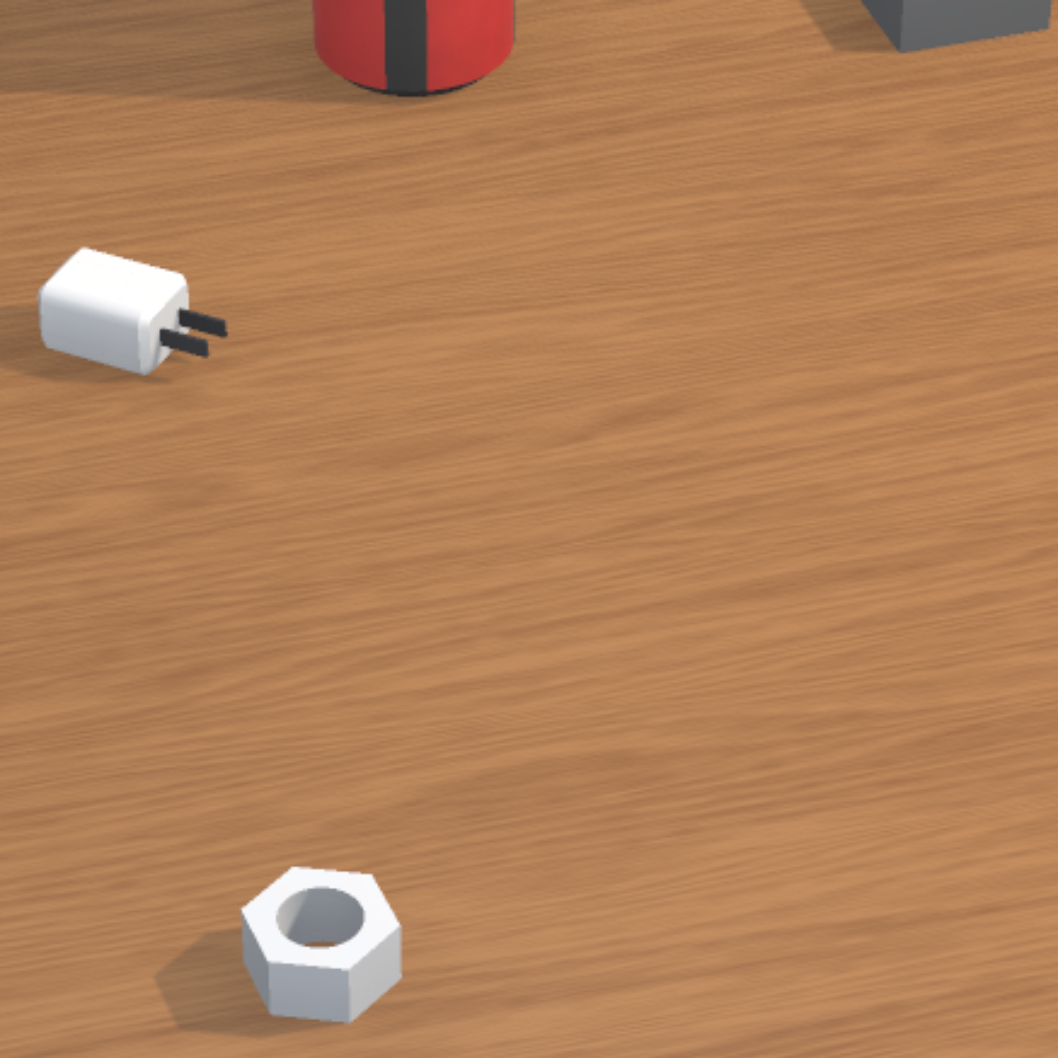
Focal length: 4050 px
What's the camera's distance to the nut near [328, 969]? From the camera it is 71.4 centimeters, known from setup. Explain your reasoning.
Depth = 71.4 cm (as stated)
So the depth is 71.4 cm.
